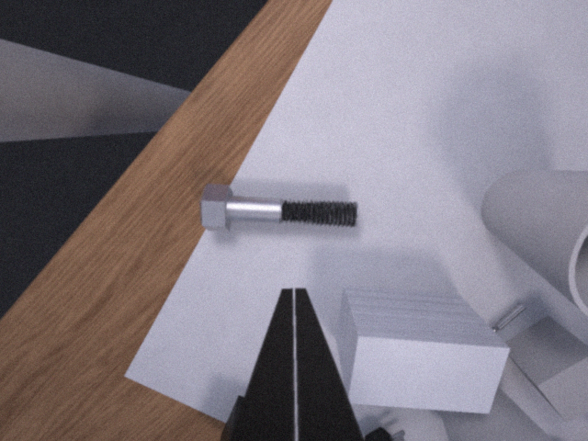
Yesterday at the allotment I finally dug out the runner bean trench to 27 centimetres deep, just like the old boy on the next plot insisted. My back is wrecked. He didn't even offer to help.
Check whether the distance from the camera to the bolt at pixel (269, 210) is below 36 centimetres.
yes
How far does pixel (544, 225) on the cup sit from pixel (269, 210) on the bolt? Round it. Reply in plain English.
Around 16 centimetres, point to point.
